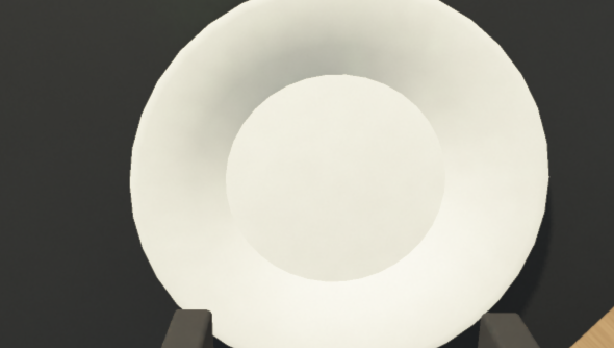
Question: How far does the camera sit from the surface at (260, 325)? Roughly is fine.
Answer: 24 cm

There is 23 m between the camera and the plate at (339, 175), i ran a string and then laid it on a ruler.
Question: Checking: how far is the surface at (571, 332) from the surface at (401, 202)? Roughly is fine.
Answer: 9 cm

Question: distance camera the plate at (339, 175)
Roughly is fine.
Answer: About 23 cm, going by the photo. Is 23 m a typo?

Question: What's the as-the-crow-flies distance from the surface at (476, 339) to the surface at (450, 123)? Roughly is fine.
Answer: 9 cm

